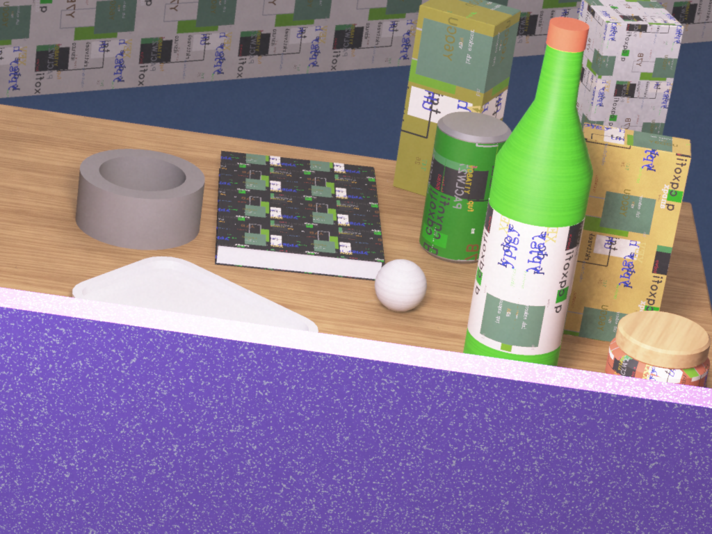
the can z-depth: 2.02 metres
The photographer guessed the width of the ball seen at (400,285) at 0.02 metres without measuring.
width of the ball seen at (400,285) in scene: 0.04 metres
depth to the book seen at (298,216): 2.06 metres
